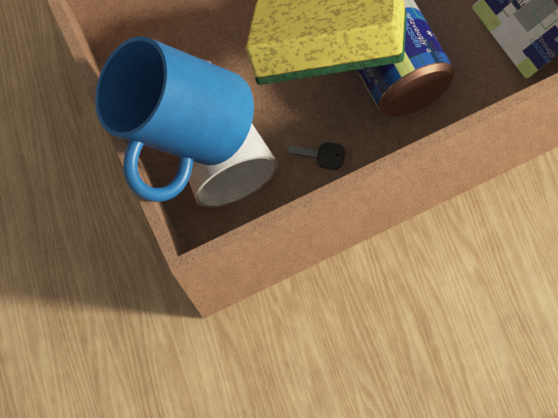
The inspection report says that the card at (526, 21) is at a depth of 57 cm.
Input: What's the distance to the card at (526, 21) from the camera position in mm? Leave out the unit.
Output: 570
